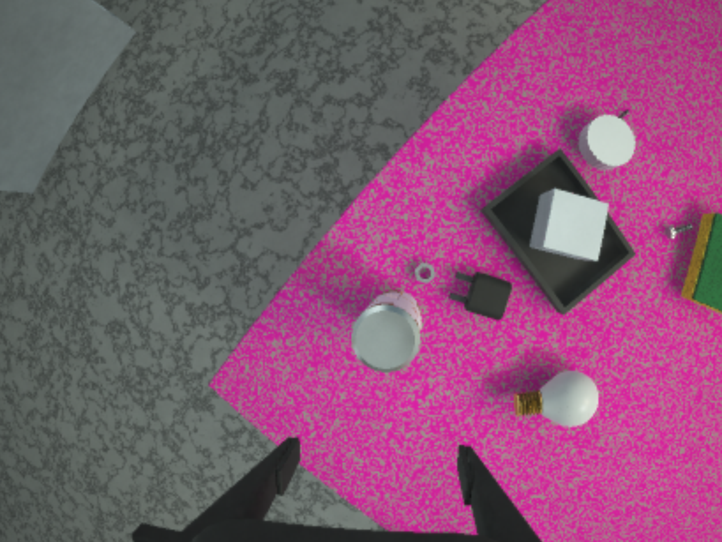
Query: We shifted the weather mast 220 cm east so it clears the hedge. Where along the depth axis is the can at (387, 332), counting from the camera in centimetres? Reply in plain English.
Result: Looks like 34.1 centimeters.
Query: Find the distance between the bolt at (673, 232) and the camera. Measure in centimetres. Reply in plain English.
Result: 41.5 centimeters from the camera.
